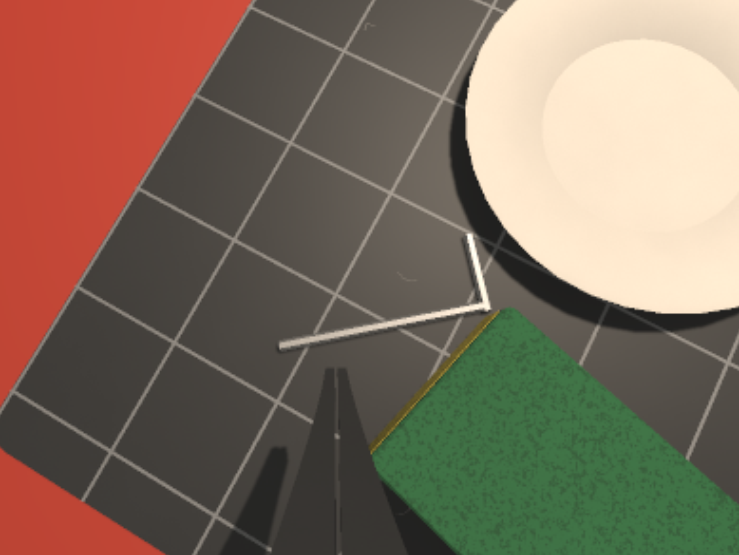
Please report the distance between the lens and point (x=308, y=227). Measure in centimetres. 23.2
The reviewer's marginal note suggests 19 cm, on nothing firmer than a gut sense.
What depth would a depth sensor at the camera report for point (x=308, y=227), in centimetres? 23.2
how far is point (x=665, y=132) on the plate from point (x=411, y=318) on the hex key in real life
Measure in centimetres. 12.2
